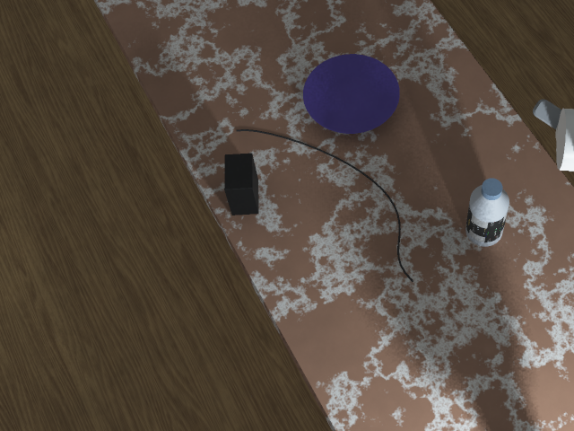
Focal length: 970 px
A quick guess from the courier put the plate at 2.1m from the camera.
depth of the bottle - 1.43m
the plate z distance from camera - 1.65m
